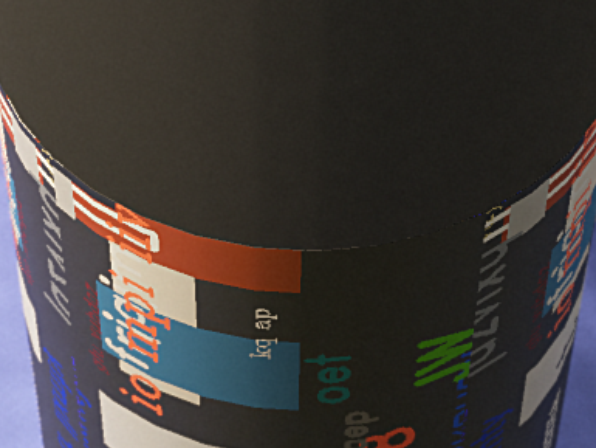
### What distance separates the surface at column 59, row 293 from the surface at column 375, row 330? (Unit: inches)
1.9in.

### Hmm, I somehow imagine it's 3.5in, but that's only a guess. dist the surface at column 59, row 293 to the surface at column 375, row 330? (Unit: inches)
1.9in.

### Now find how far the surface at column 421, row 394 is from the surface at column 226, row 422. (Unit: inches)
1.1in.

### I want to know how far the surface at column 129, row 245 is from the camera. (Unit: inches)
12.2in.

